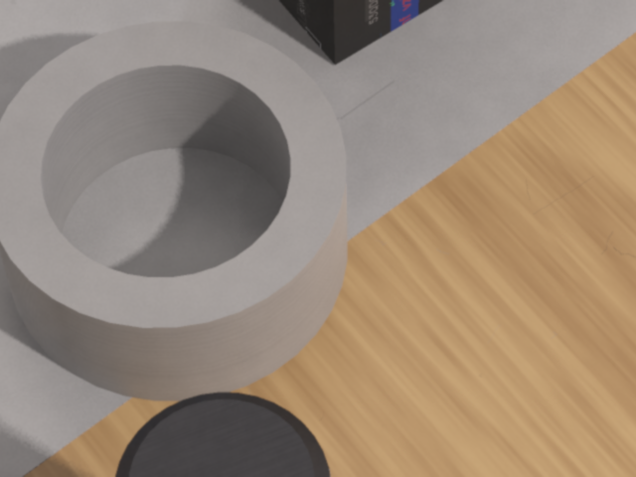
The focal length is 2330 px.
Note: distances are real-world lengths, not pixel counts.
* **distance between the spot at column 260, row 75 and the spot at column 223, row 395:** 17.3 centimetres
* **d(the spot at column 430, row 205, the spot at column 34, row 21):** 15.3 centimetres
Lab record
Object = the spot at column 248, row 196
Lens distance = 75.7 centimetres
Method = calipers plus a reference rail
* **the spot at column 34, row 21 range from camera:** 79.4 centimetres
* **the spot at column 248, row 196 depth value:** 75.7 centimetres
